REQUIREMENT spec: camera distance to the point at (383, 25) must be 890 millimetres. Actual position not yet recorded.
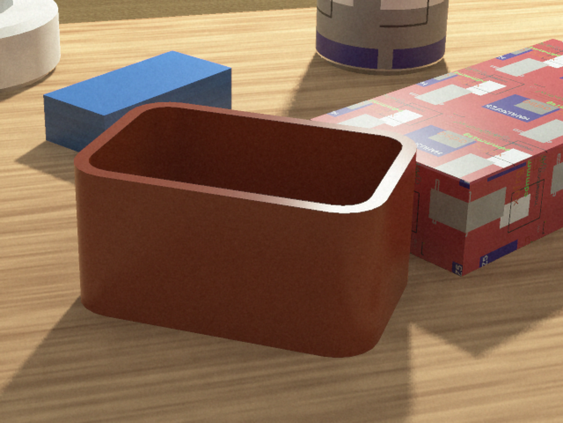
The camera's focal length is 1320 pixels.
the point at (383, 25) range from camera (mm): 713
